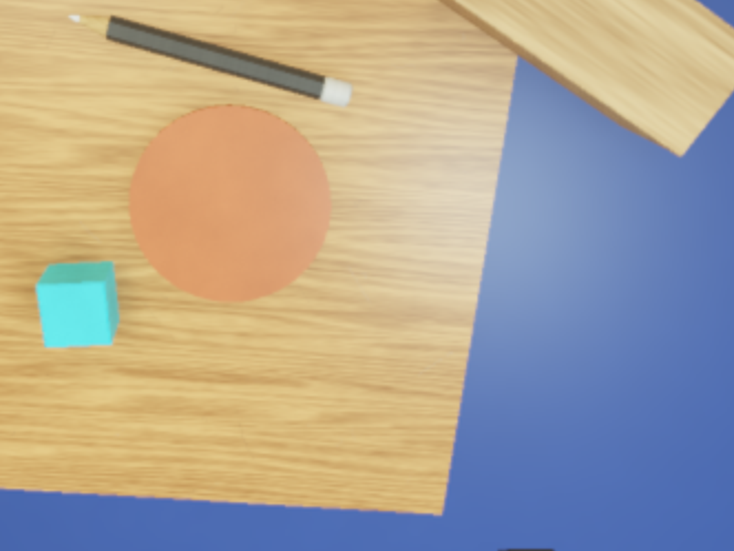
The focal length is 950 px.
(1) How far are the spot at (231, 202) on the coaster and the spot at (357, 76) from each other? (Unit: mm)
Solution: 79mm.
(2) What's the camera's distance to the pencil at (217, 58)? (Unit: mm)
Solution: 402mm.
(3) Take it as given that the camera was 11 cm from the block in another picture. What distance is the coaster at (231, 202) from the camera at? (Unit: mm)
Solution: 430mm.
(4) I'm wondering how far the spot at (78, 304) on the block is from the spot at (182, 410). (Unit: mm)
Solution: 86mm.
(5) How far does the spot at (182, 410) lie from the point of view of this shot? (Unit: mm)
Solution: 466mm.
